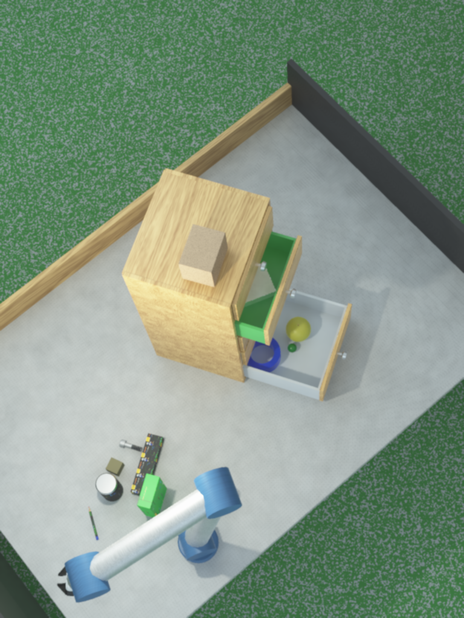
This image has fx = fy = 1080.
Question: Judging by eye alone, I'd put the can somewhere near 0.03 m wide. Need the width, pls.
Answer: 0.06 m

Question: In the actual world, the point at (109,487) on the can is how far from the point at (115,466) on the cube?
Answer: 0.11 m

